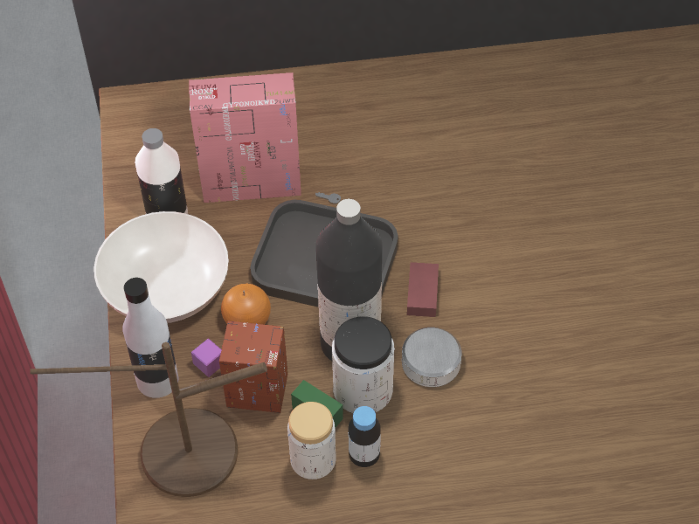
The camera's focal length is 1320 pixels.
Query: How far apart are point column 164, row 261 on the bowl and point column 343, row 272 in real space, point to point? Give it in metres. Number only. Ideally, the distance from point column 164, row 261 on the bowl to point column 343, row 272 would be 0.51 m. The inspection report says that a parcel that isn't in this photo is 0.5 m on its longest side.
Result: 0.4
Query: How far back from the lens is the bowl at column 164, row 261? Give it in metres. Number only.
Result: 2.01
